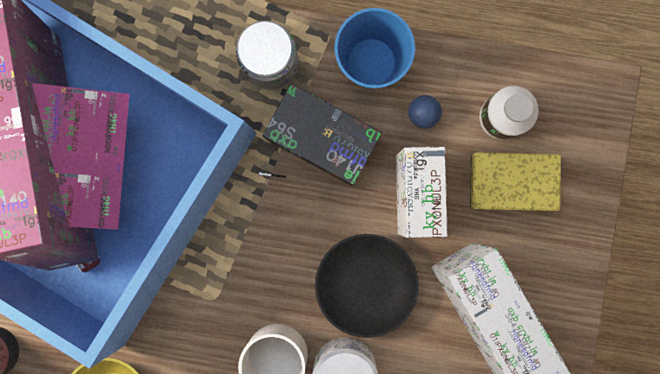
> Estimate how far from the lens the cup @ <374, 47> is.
Roughly 122.2 cm.
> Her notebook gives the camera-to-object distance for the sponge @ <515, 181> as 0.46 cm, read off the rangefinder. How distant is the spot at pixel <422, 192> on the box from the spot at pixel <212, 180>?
Roughly 22.5 cm.
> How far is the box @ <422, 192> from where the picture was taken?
Roughly 105.6 cm.
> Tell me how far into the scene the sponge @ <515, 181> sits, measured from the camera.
I think there's been a mix-up: it looks like 119.1 cm, not 0.46 cm.
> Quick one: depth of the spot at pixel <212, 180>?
Roughly 109.4 cm.
